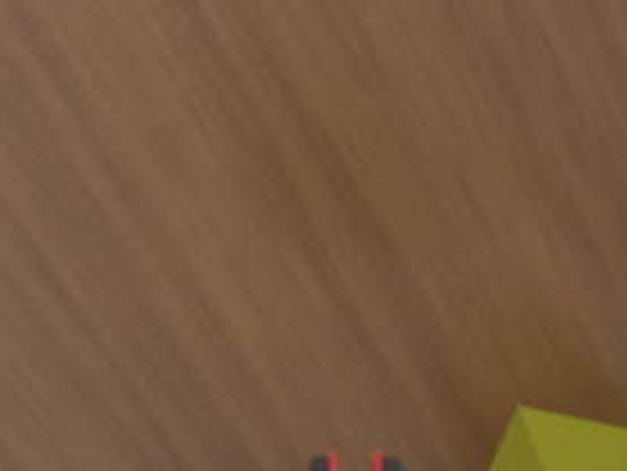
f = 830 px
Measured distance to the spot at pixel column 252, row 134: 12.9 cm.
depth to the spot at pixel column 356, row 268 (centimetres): 14.1
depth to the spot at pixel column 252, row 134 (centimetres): 12.9
